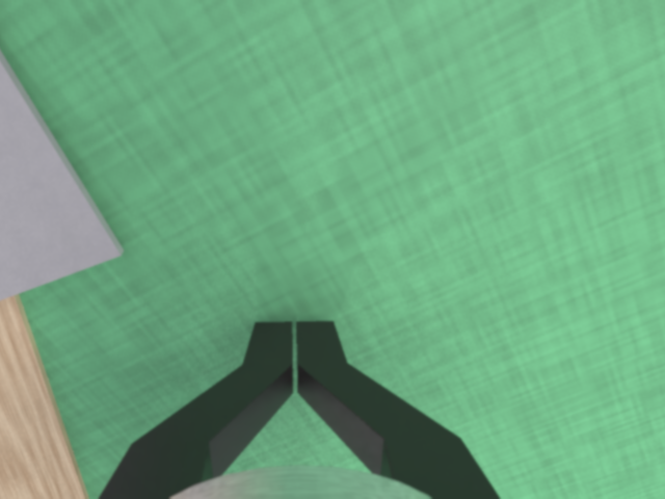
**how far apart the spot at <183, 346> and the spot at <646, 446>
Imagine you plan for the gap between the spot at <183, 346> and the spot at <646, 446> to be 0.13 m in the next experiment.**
Roughly 0.15 m in a straight line.

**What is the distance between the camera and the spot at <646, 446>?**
0.17 m from the camera.

